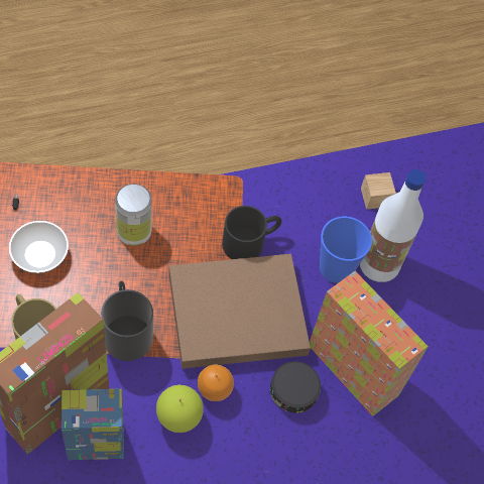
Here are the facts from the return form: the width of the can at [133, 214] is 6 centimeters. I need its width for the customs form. 6 centimeters
